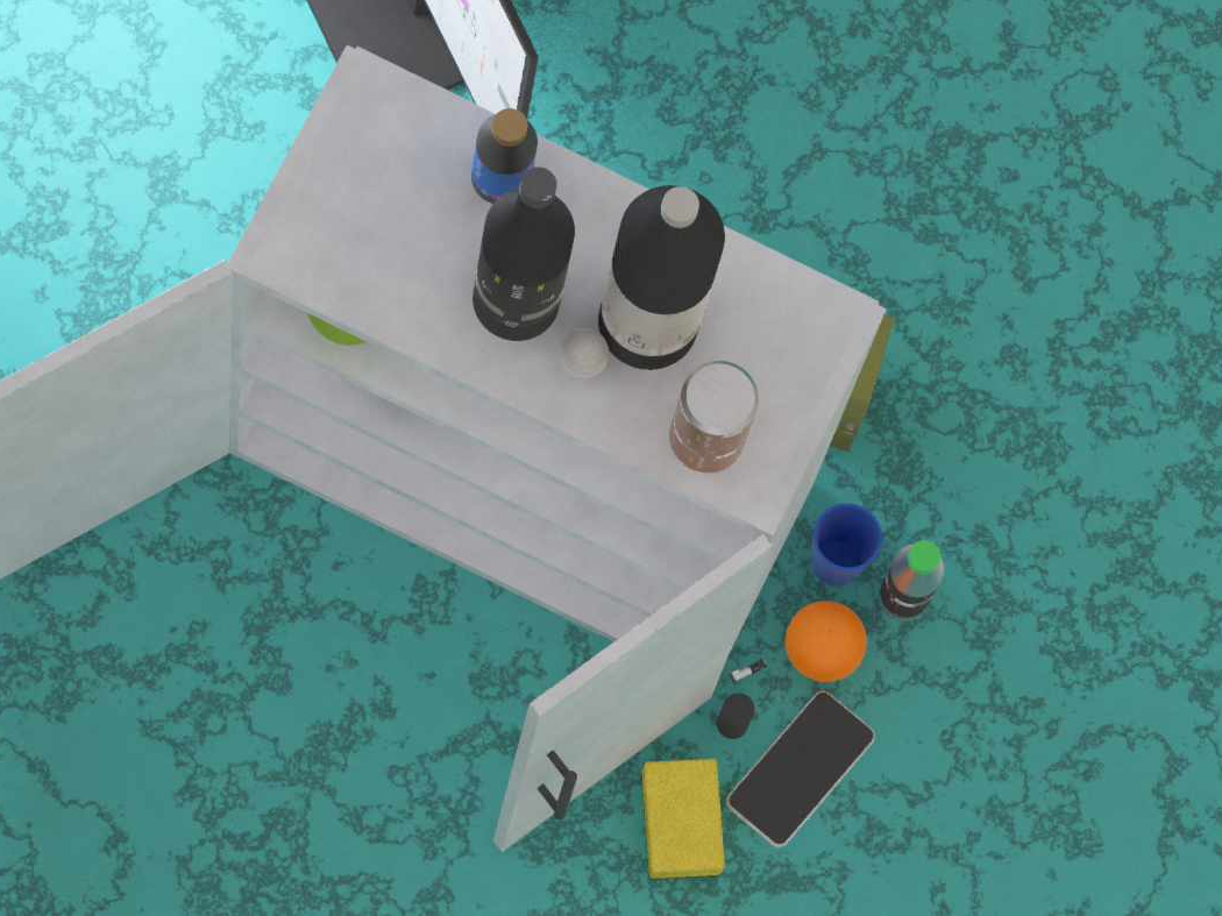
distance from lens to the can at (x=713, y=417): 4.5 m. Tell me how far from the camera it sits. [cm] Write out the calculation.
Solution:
Depth ≈ 450.0 cm (given)
No estimate is needed, so the answer is 450.0 cm.
